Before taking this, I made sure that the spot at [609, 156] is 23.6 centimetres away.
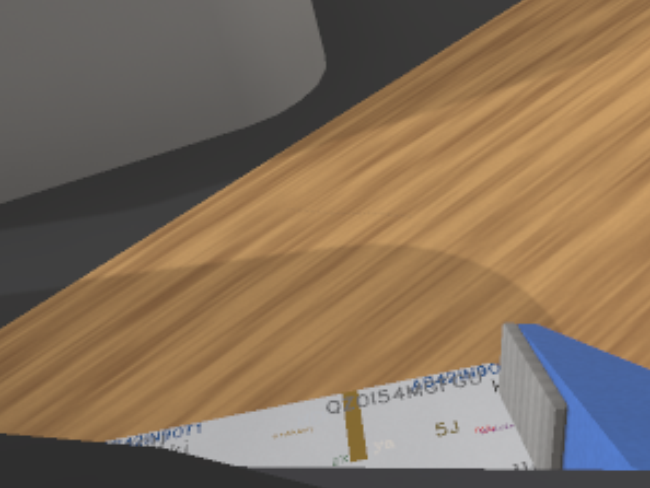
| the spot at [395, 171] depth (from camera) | 25.1 centimetres |
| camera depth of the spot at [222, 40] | 27.1 centimetres |
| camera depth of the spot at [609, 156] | 23.6 centimetres |
